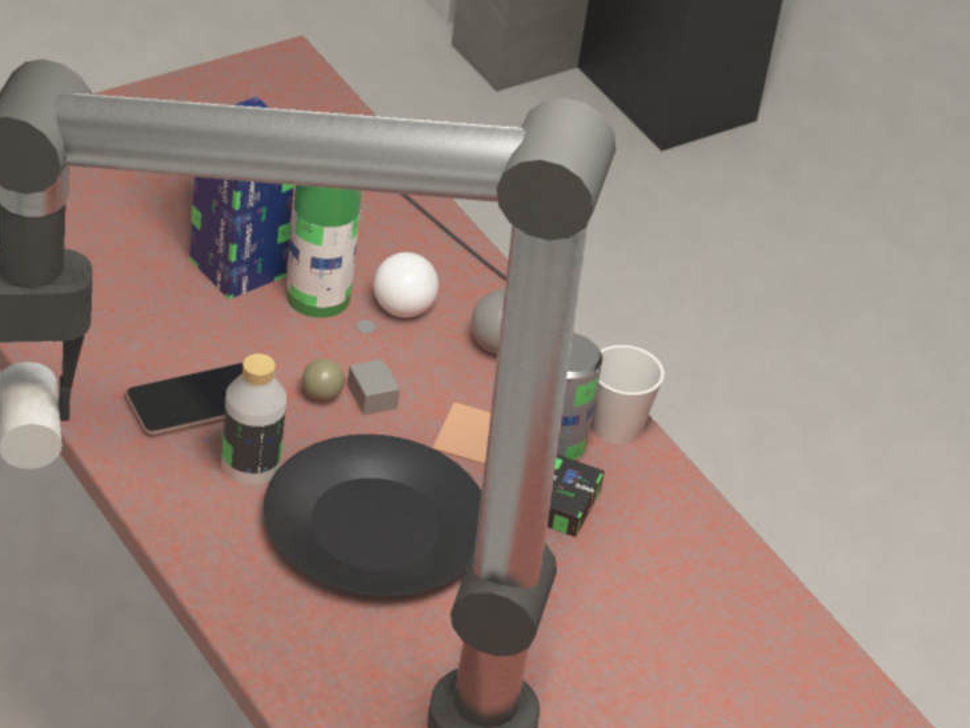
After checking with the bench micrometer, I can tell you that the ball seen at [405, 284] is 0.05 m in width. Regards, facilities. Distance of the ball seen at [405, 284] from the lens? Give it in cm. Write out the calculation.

Physical size ≈ 5.0 cm (given)
Edge pixels: (383, 262), (428, 307)
Apparent size = √((428 − 383)² + (307 − 262)²) = 64 px
Focal length ≈ 3050 px
Distance = focal length × physical size / apparent size = 3050 × 5.0 / 64 = 238.3 cm
